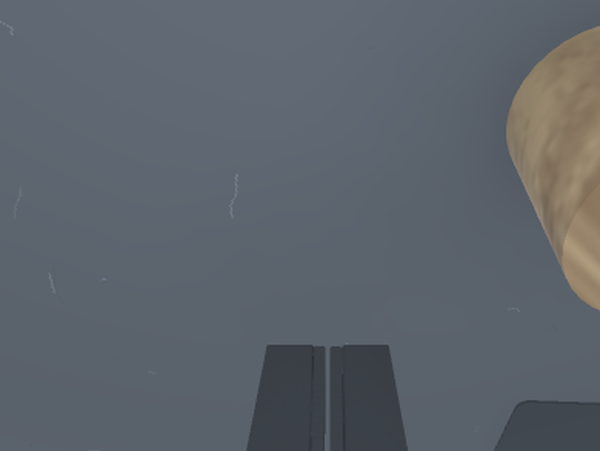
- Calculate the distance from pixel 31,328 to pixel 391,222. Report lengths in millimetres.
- 85 millimeters
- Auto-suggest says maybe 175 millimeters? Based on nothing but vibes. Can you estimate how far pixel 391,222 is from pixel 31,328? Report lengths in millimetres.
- 85 millimeters
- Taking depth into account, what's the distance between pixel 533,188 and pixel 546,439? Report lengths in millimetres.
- 105 millimeters
